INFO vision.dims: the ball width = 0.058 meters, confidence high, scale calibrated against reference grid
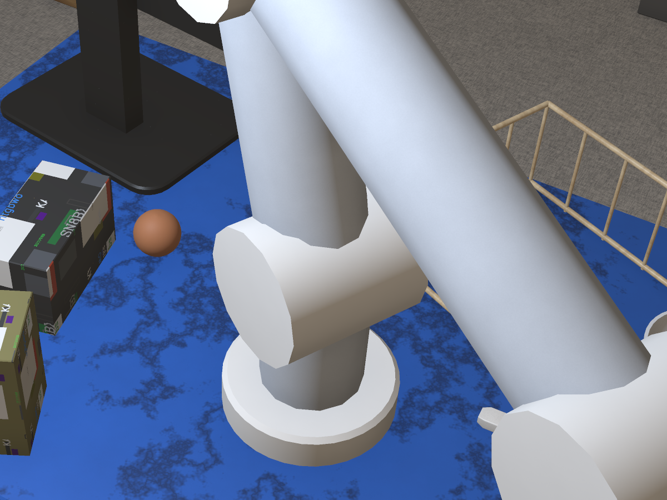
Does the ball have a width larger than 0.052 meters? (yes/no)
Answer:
Yes.
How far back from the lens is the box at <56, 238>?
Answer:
1.364 meters.
